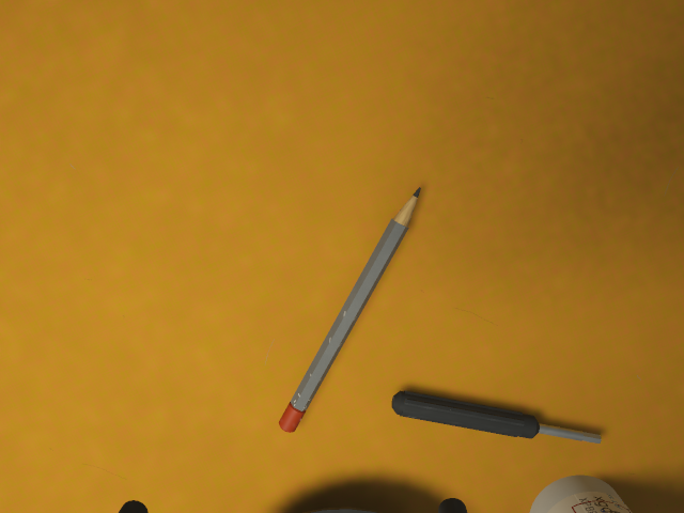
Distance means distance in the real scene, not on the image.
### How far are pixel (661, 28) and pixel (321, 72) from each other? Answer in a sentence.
Measured point to point, pixel (661, 28) and pixel (321, 72) are 161 mm apart.

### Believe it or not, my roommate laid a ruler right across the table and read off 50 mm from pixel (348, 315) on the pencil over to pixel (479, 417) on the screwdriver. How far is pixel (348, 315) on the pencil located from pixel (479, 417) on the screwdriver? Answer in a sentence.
A straight line from pixel (348, 315) on the pencil to pixel (479, 417) on the screwdriver would be 50 mm long.

